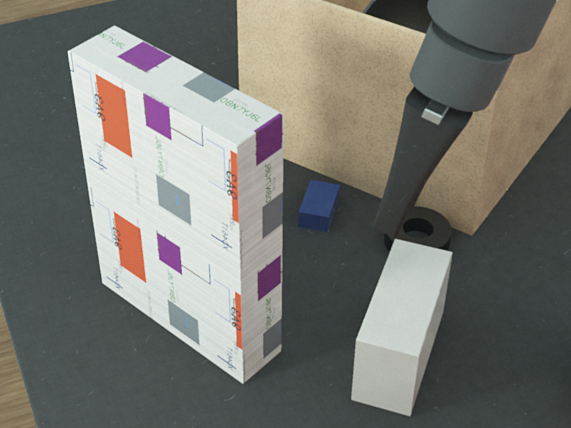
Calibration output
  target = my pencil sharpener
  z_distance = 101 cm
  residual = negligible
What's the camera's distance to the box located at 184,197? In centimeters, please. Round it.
90
